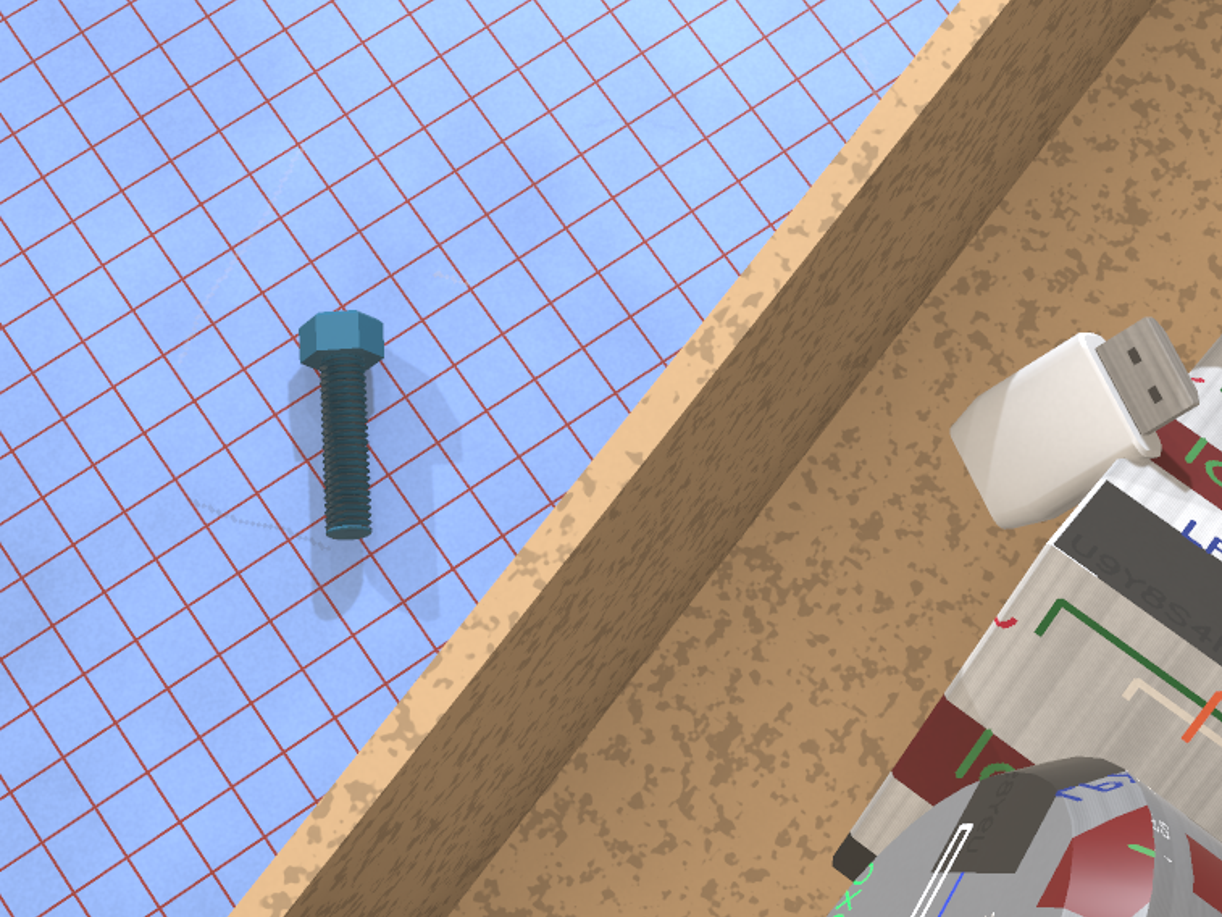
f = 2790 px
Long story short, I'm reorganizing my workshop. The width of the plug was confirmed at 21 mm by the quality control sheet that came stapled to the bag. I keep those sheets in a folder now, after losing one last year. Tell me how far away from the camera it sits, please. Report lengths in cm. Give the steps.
True span ≈ 2.1 cm (as stated)
Opposite edges: (1039, 358), (1106, 470)
Span in the image = √((1106 − 1039)² + (470 − 358)²) = 131 px
Distance from the camera = focal length × true span / span in the image = 2790 × 2.1 / 131 = 44.7 cm
